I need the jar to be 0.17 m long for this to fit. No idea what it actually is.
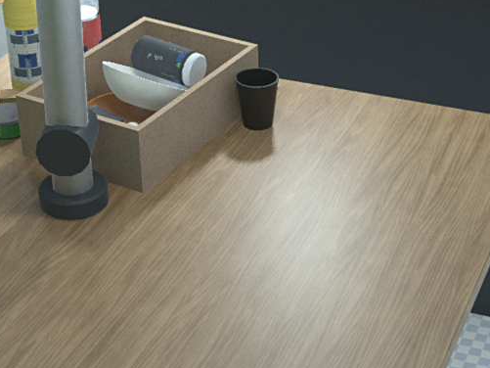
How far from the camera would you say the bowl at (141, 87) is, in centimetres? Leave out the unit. 226
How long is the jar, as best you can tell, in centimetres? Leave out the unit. 14
